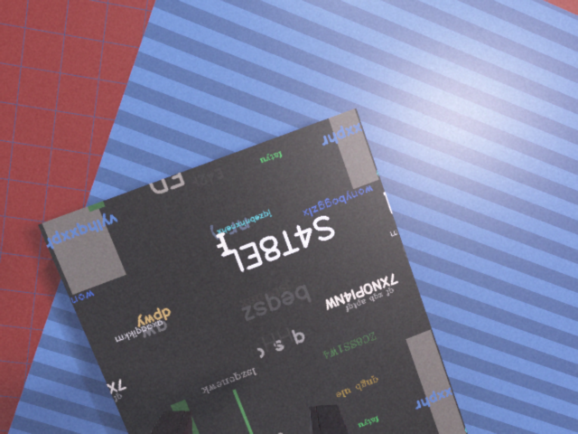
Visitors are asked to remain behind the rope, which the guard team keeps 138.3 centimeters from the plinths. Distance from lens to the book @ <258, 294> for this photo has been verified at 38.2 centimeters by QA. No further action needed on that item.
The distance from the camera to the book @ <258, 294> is 38.2 centimeters.
